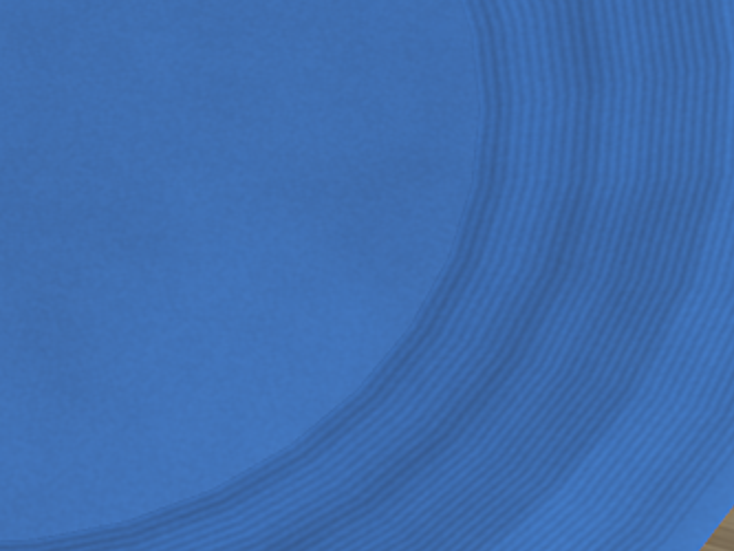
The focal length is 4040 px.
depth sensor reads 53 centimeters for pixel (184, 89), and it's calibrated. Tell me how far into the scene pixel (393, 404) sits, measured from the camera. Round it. 51 centimeters
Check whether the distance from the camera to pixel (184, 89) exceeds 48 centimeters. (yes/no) Yes
